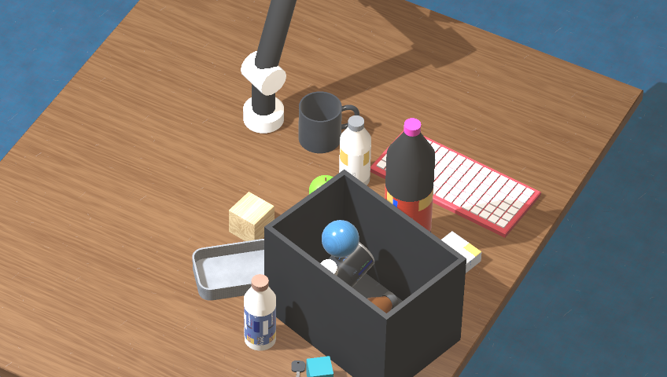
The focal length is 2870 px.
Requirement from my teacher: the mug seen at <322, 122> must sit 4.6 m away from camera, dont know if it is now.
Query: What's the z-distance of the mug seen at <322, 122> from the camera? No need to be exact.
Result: 5.4 m
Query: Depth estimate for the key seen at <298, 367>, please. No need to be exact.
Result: 5.1 m
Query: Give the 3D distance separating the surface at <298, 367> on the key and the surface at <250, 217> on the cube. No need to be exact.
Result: 0.3 m
